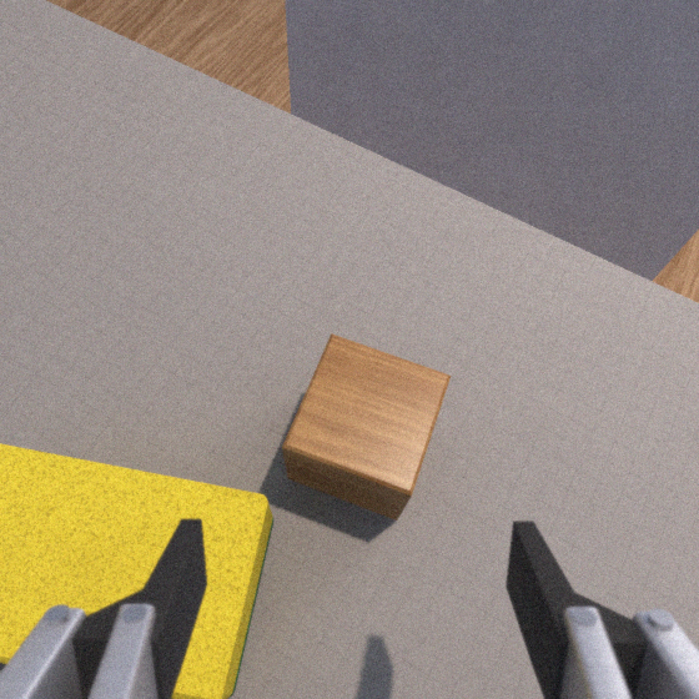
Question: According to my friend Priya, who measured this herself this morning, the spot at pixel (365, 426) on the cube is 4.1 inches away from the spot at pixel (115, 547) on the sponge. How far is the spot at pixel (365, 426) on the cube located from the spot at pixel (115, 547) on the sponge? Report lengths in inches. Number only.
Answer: 4.1

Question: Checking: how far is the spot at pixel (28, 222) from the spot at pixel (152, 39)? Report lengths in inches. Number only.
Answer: 49.8

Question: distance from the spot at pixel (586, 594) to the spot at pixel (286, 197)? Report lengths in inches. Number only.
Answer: 9.9

